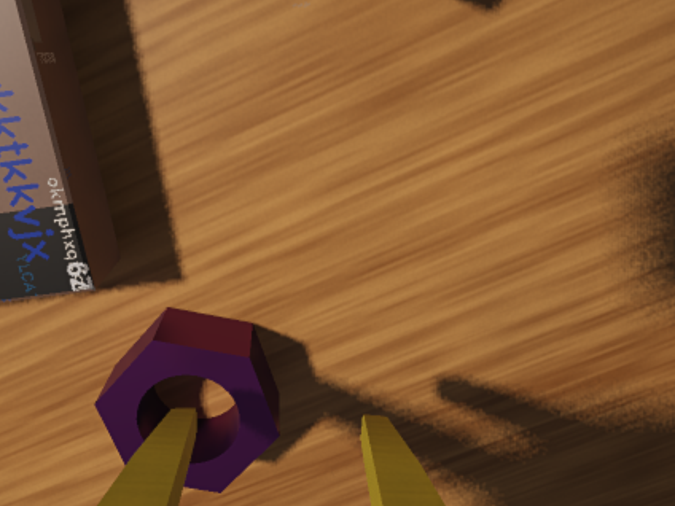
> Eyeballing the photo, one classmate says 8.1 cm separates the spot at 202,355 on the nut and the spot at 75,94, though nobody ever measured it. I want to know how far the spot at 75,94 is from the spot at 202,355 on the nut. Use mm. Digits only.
64
